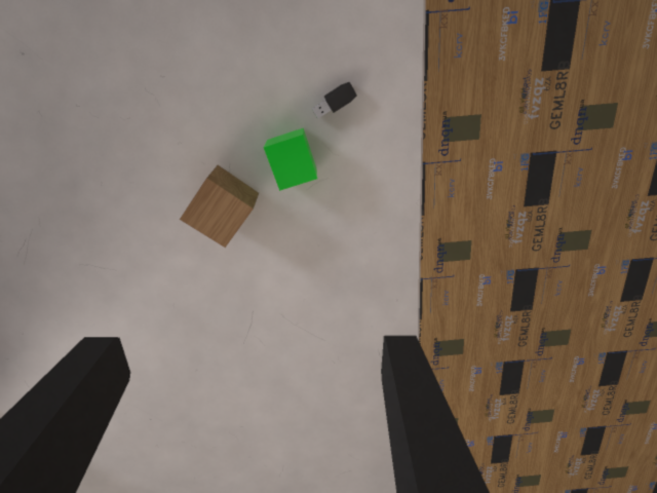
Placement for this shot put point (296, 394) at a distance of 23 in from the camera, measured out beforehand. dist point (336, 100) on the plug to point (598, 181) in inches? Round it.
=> 68 in
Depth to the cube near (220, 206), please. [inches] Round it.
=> 16 in
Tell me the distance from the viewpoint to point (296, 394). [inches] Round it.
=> 23 in
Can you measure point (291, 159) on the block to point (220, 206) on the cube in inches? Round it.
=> 3 in
